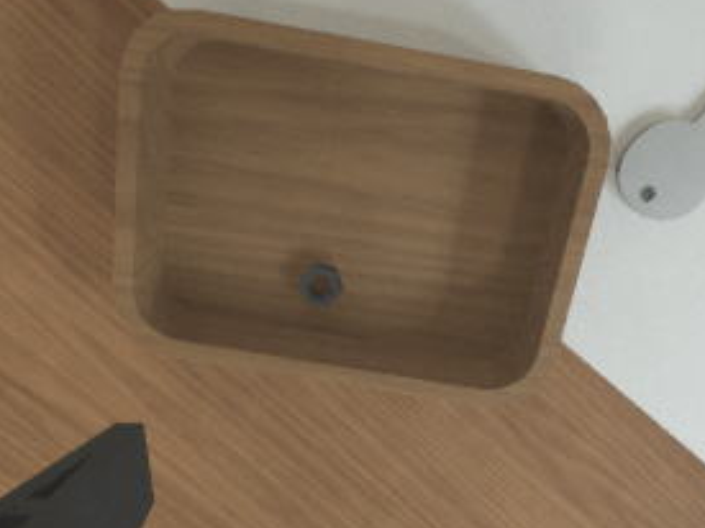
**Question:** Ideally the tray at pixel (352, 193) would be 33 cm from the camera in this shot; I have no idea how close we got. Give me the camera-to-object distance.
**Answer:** 16 cm

